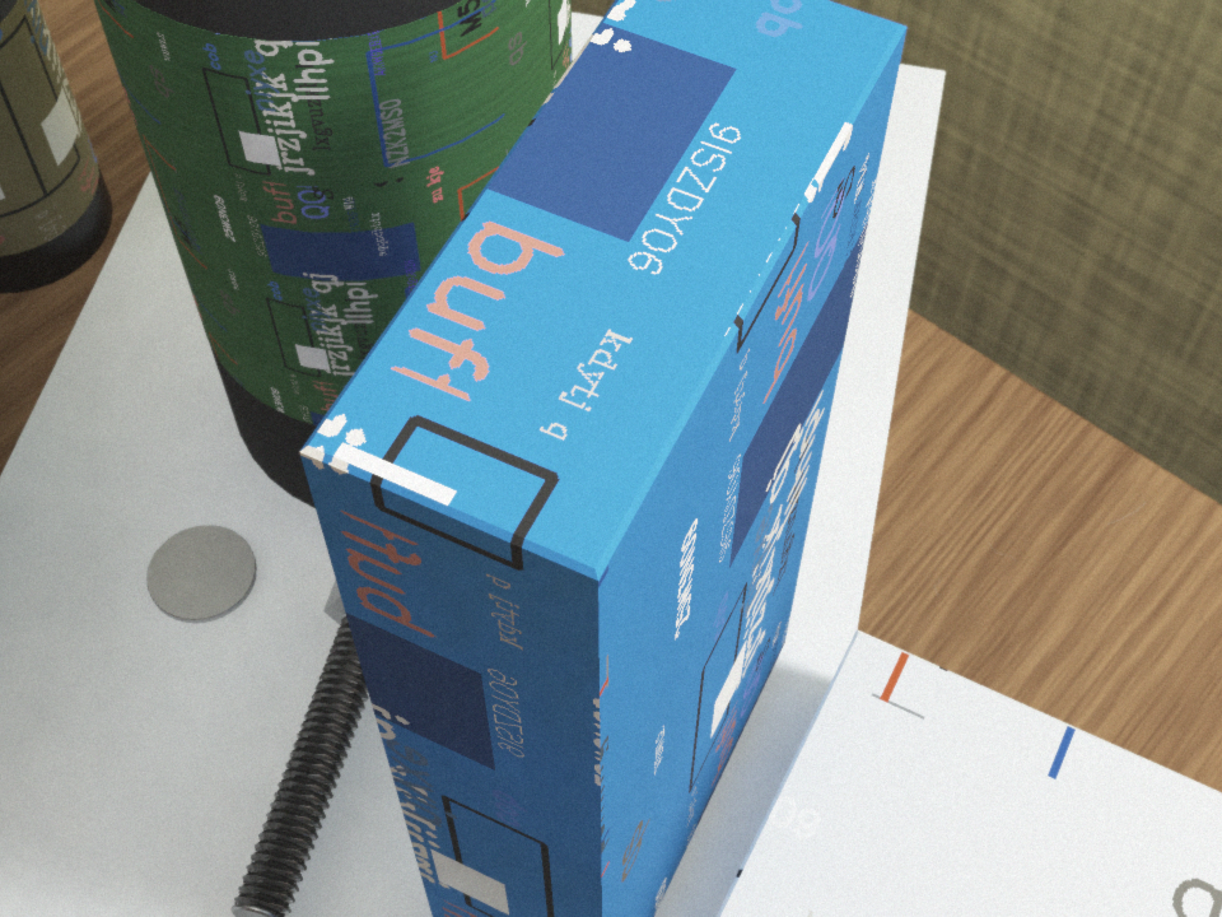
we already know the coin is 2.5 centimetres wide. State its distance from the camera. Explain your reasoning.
Real span = 2.5 cm (given)
Opposite edges: (153, 598), (251, 549)
Span in pixels = √((251 − 153)² + (598 − 549)²) = 110 px
Focal length ≈ 1680 px
Depth = focal length × real span ÷ span in pixels = 1680 × 2.5 ÷ 110 = 38.2 cm
